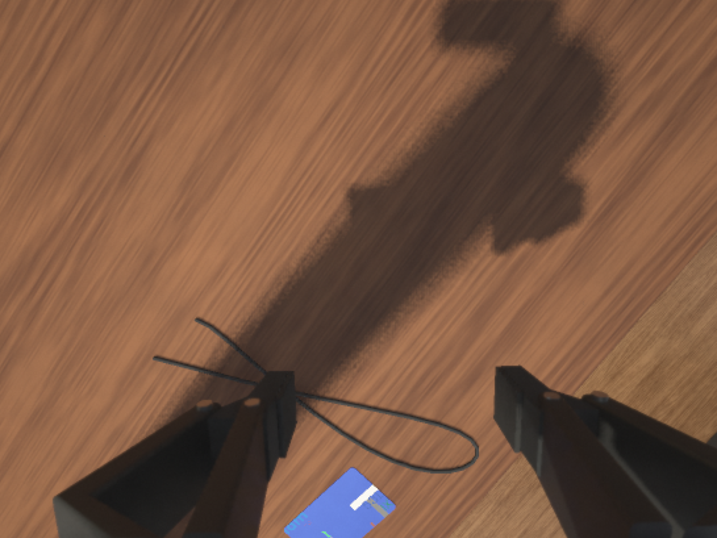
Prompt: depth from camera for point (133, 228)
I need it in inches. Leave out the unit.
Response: 11.3

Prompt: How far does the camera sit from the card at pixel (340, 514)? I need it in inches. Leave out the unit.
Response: 12.6

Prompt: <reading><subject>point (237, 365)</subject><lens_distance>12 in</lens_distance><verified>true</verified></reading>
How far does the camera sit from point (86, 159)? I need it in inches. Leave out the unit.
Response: 11.2

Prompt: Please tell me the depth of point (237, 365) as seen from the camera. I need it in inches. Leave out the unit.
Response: 12

